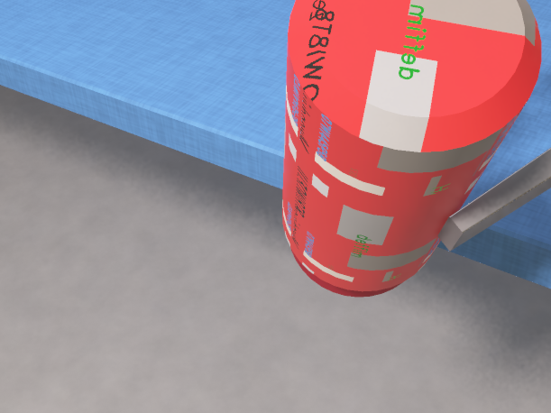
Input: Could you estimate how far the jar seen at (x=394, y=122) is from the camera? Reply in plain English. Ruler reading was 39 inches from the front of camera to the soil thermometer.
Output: Relative to the camera, the jar seen at (x=394, y=122) sits at a depth of 7 inches.
